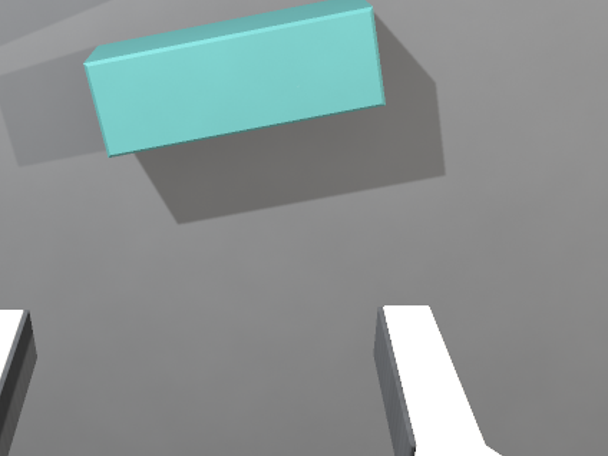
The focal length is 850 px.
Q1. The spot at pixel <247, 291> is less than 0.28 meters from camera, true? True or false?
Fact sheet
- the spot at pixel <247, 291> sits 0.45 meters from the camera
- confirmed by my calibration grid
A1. False.

